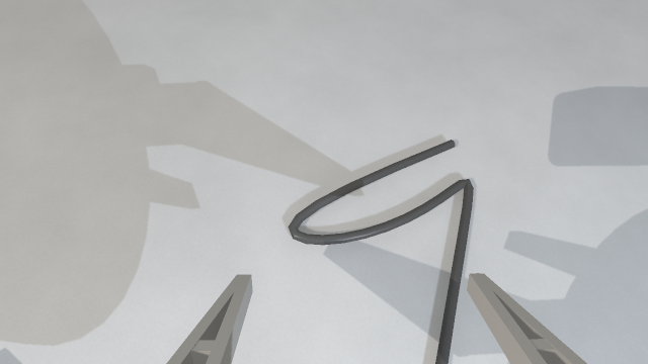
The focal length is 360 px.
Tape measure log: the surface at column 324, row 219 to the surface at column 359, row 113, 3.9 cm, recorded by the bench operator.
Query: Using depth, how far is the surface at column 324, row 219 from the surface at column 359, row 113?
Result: 3.9 cm.
